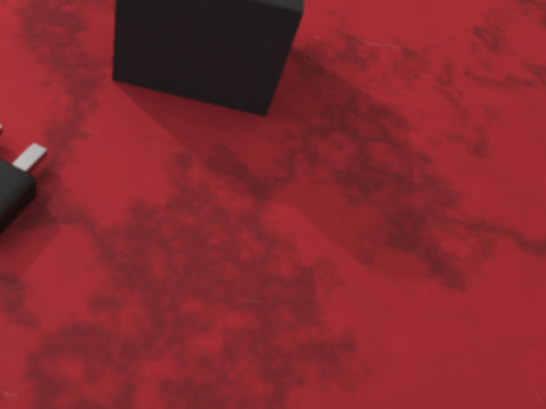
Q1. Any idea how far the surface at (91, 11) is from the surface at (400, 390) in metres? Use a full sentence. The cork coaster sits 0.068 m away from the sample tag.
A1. The vector from the surface at (91, 11) to the surface at (400, 390) has a length of 0.243 m.

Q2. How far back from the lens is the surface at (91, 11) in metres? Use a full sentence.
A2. The distance from the camera to the surface at (91, 11) is 0.296 m.

